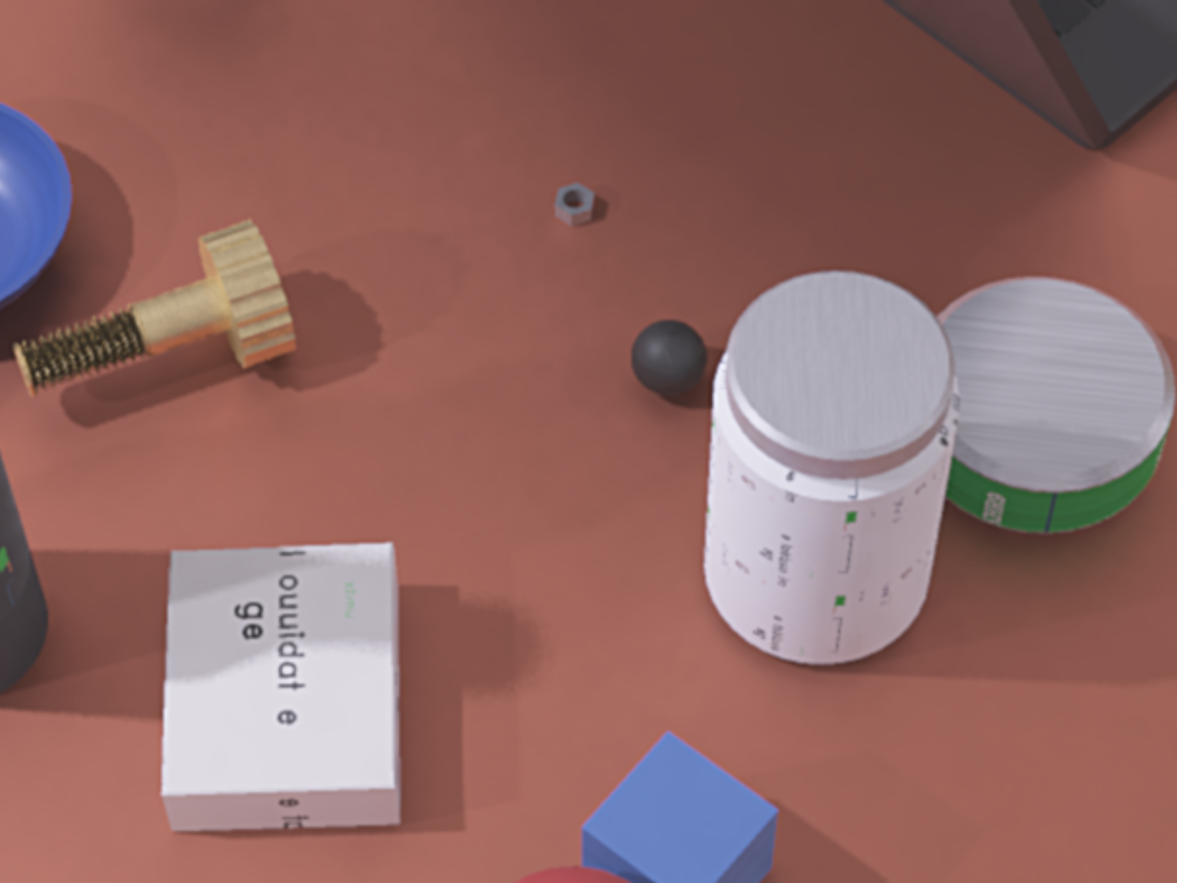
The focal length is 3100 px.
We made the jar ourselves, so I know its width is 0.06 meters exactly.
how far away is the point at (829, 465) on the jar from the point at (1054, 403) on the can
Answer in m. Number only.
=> 0.12
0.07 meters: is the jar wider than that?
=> no
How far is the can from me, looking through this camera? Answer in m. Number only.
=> 0.87
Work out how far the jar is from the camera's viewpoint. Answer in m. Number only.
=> 0.77
